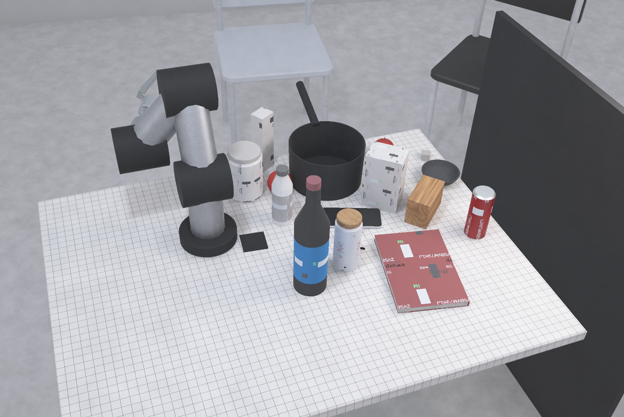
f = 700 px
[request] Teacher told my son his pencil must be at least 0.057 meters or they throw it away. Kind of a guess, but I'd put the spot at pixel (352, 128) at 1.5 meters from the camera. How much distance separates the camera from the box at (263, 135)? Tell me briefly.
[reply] The camera depth at the box at (263, 135) is 1.82 meters.
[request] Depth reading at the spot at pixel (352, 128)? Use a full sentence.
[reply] Along the camera's viewing axis, the spot at pixel (352, 128) is 1.87 meters out.
